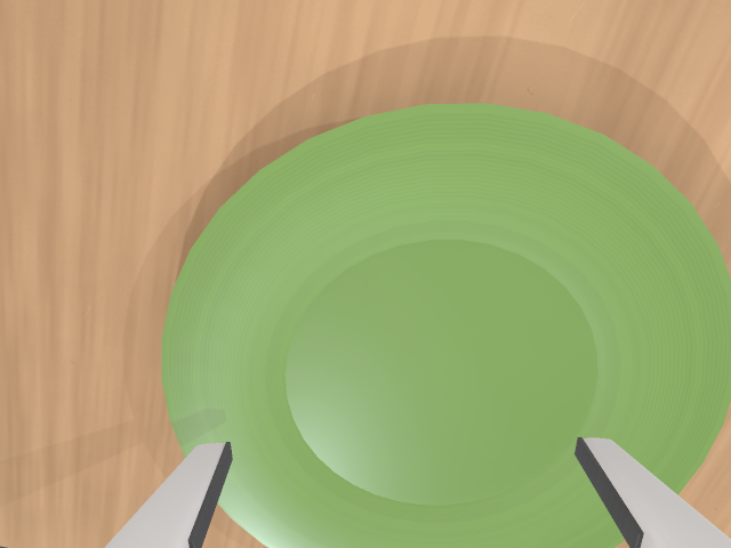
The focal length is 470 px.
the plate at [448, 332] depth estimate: 20.2 cm
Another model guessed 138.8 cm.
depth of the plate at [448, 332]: 20.2 cm
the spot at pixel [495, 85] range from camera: 17.1 cm
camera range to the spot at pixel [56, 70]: 17.4 cm
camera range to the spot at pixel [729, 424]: 21.9 cm
